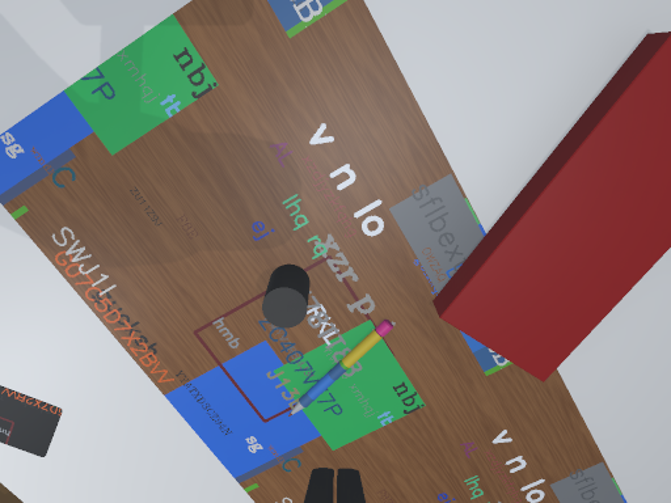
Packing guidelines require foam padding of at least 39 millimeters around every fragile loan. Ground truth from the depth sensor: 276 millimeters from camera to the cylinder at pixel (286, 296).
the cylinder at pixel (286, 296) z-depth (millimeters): 276
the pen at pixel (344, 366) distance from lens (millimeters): 322
